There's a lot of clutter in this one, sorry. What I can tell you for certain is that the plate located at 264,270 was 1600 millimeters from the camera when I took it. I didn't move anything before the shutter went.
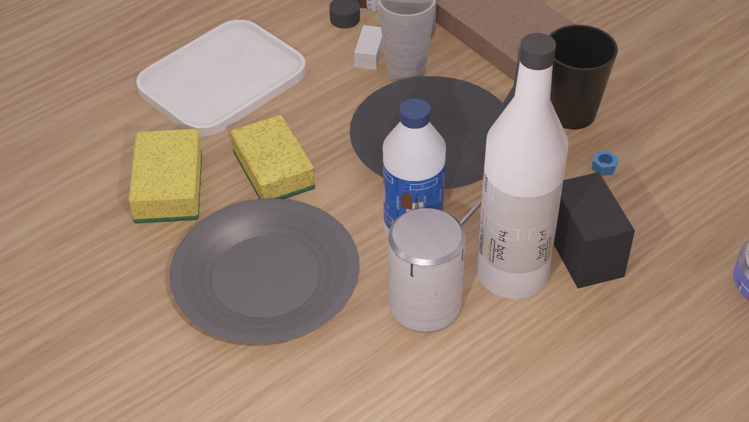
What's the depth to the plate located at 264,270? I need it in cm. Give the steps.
Distance from the camera = 160.0 cm (as stated)
Answer: 160.0 cm
